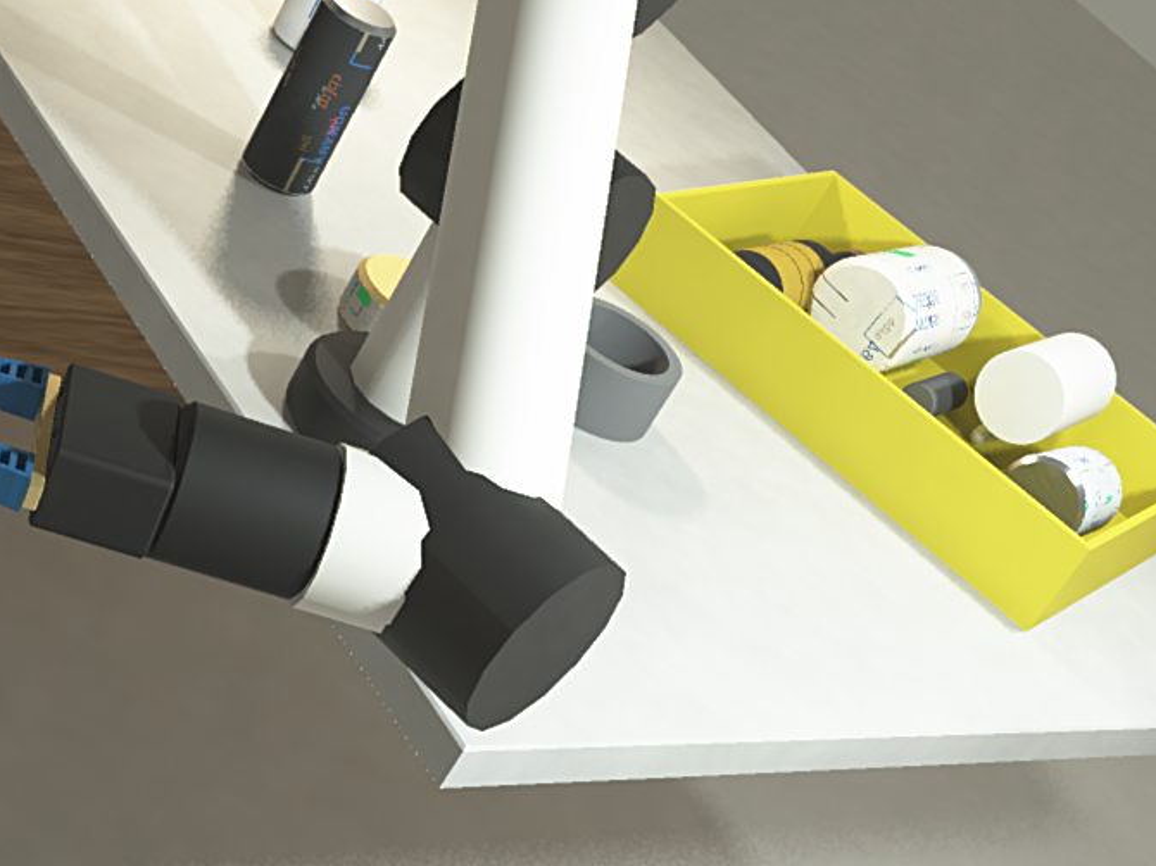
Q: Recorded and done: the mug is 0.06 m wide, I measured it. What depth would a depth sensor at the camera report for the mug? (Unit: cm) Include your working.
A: Physical size ≈ 6.0 cm (as stated)
Edge pixels: (1024, 347), (1052, 434)
Apparent size = √((1052 − 1024)² + (434 − 347)²) = 91 px
Focal length ≈ 2420 px
Depth = focal length × physical size ÷ apparent size = 2420 × 6.0 ÷ 91 = 159.6 cm
